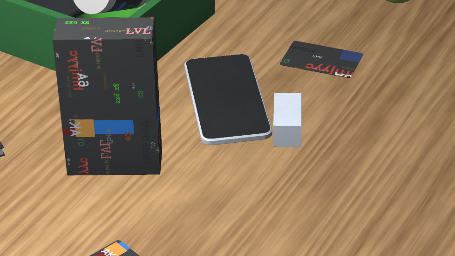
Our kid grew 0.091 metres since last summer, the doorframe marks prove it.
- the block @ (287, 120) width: 0.03 metres
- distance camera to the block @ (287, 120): 1.45 metres
